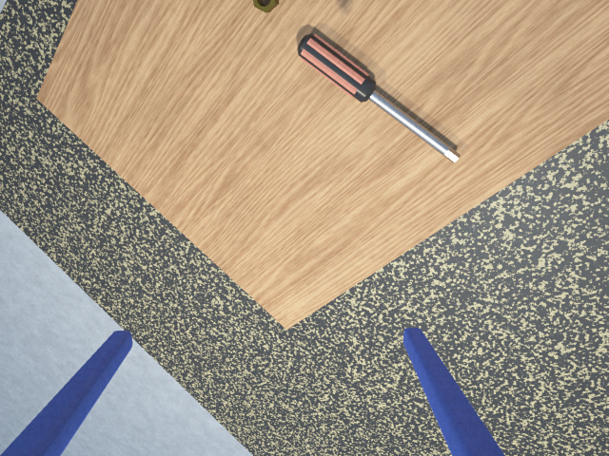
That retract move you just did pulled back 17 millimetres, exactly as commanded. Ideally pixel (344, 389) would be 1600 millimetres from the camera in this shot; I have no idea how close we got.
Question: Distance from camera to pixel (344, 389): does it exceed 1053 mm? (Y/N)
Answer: N

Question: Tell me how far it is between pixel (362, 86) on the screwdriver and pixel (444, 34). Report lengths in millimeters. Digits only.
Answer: 62

